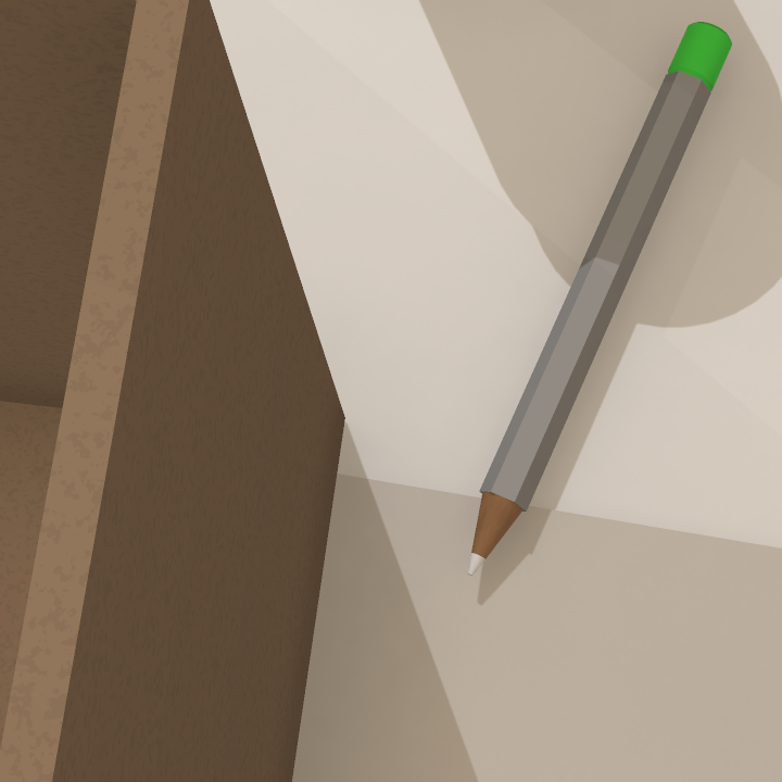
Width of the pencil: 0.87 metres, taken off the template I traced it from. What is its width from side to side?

That 0.87 metres doesn't fit this picture. I'd estimate 0.011 metres.

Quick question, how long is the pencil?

0.134 metres

